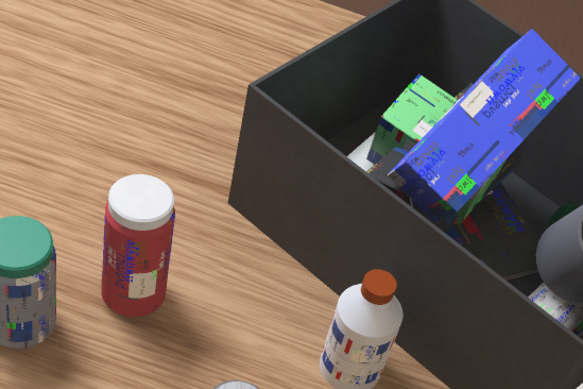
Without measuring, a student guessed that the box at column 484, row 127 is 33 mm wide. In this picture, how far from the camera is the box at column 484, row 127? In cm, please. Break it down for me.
Real span ≈ 7.0 cm
Endpoints: (457, 100), (511, 152)
Span in the image = √((511 - 457)² + (152 - 100)²) = 75 px
Focal length ≈ 1110 px
Distance from the camera = focal length × real span / span in the image = 1110 × 7.0 / 75 = 103.6 cm
